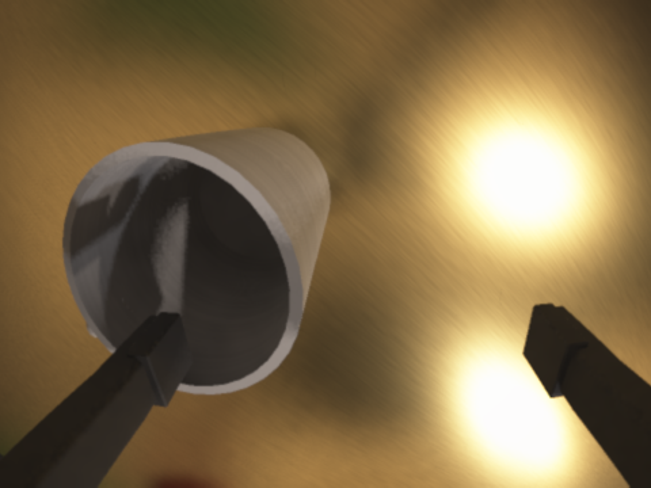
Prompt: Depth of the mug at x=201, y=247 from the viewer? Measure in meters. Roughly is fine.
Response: 0.17 metres.

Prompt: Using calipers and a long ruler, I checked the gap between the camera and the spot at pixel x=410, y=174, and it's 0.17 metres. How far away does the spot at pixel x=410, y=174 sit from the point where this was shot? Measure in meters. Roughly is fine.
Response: 0.17 metres.

